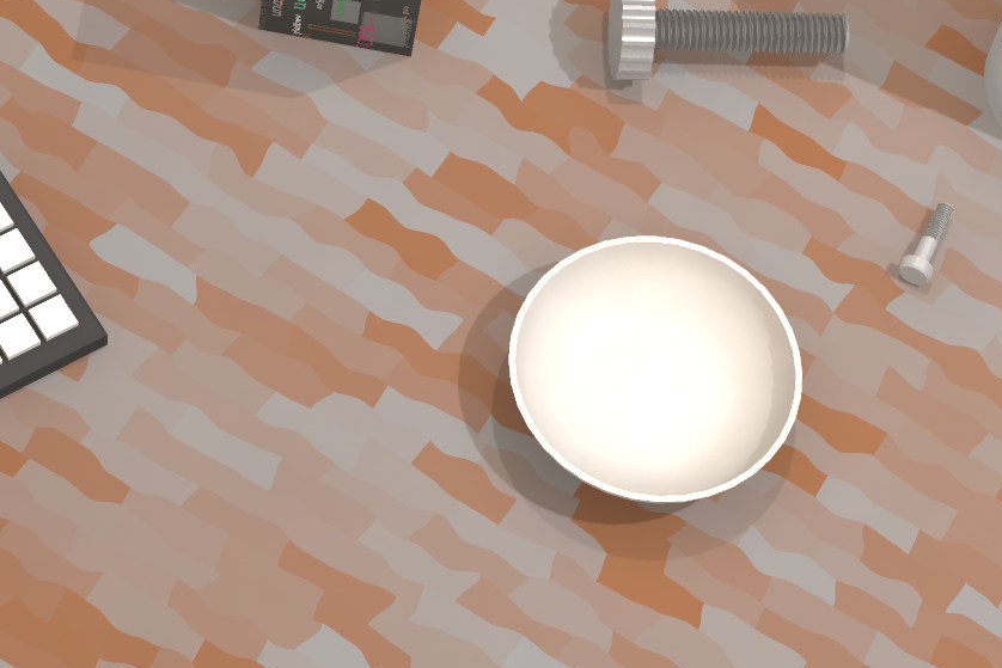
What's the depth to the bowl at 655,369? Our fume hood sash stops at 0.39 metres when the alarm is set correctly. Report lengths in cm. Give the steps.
Actual size ≈ 13.1 cm
Edges: (509, 369), (801, 369)
Apparent size = 801 - 509 = 292 px
Focal length ≈ 4020 px
Distance = focal length * actual size / apparent size = 4020 * 13.1 / 292 = 180.3 cm
